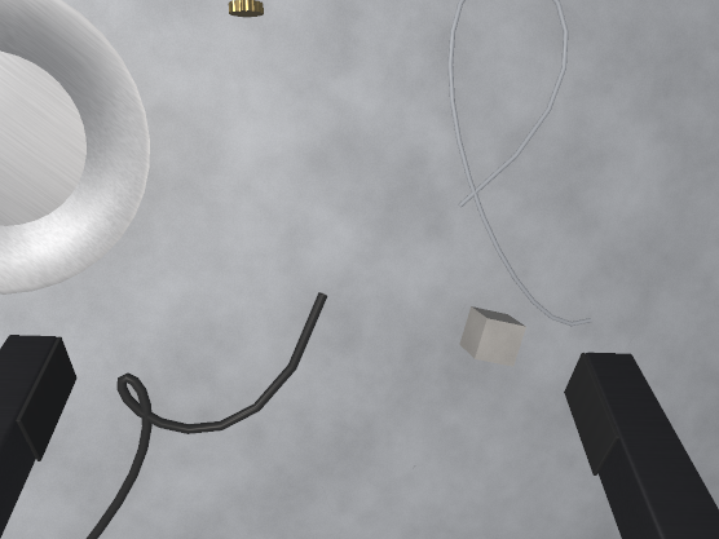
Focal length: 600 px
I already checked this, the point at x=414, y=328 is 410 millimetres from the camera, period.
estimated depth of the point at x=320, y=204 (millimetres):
380
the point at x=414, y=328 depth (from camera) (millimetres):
410
